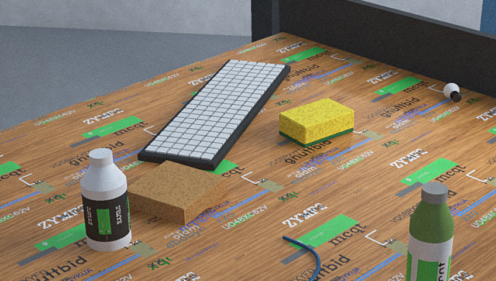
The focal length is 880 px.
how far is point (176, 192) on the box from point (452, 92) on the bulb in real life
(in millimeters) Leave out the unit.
590
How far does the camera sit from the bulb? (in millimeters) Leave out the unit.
1574
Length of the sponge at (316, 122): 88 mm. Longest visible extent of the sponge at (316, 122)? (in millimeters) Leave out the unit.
88
